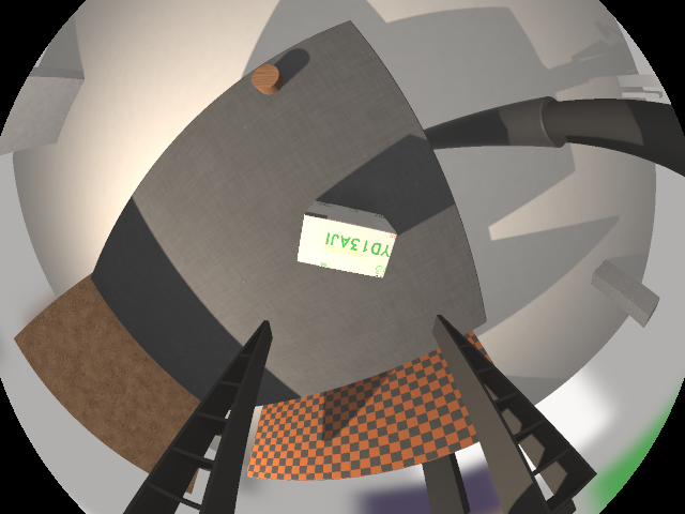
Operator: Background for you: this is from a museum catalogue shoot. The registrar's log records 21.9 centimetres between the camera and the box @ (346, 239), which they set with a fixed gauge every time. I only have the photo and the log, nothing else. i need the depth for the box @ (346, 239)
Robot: You said it's 21.9 centimetres.
